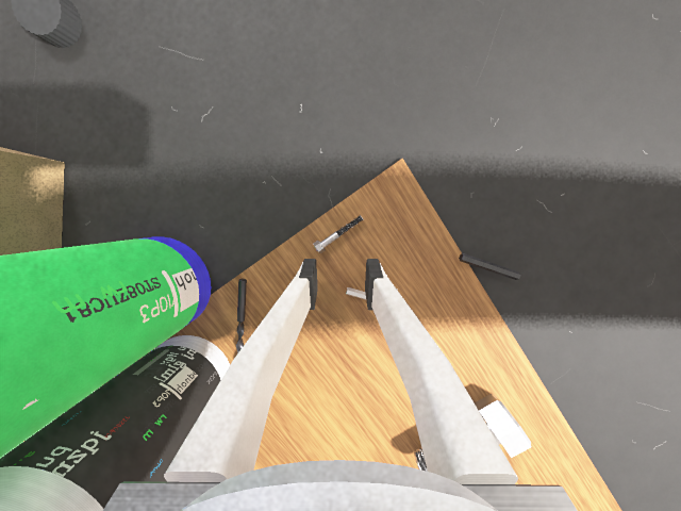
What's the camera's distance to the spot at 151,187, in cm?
17.1
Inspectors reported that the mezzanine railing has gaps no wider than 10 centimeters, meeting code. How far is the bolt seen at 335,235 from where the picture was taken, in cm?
16.6
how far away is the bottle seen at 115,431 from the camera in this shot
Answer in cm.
11
